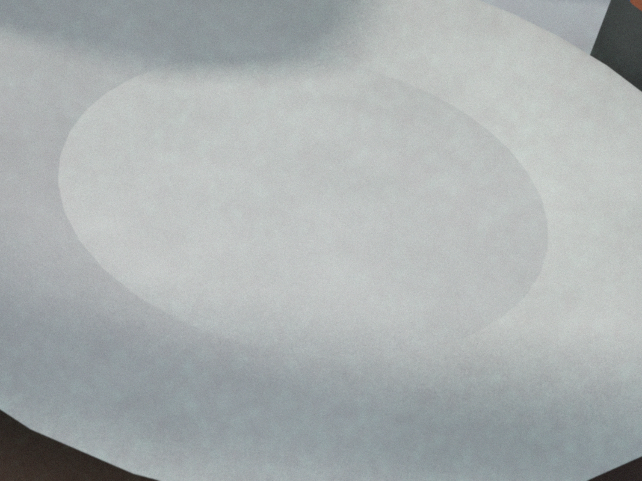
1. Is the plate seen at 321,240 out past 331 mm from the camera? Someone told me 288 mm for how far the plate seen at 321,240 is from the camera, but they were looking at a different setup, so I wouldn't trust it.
no
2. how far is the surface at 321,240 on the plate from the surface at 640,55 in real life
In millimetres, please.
148 mm
